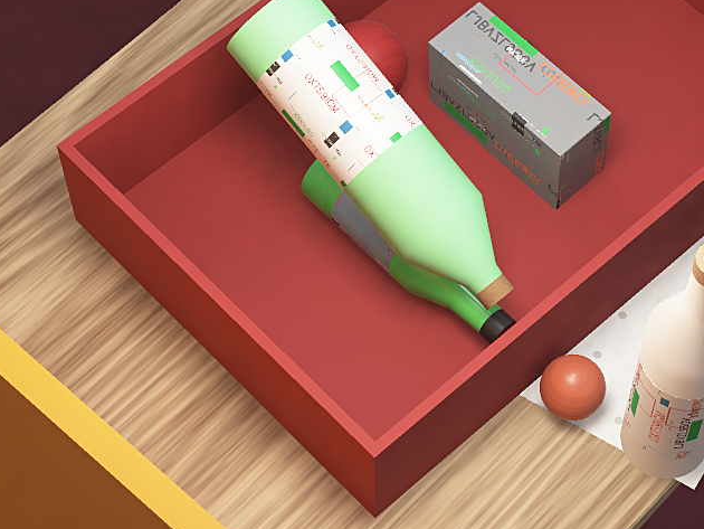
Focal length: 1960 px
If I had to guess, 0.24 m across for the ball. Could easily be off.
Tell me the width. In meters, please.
0.05
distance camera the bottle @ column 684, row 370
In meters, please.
1.5
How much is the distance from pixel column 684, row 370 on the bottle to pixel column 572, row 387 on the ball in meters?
0.16
